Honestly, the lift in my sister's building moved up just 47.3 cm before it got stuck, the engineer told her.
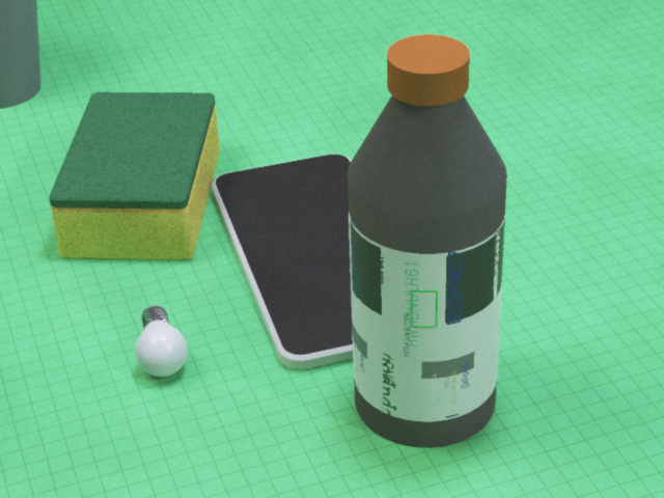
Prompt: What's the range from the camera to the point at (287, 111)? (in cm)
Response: About 79.9 cm from the camera.

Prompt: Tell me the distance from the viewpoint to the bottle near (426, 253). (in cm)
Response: It's 51.5 cm away.

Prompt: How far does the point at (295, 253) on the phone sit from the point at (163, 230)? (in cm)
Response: Around 6.5 cm, point to point.

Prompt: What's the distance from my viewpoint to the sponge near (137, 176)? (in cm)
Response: I'd say 67.9 cm.

